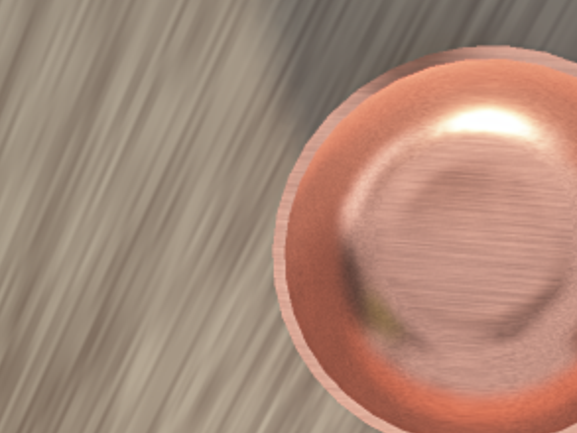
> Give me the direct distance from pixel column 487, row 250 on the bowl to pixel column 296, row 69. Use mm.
About 75 mm.
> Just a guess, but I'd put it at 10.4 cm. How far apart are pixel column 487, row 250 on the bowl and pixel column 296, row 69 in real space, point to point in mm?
About 75 mm.
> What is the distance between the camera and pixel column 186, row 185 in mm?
About 221 mm.
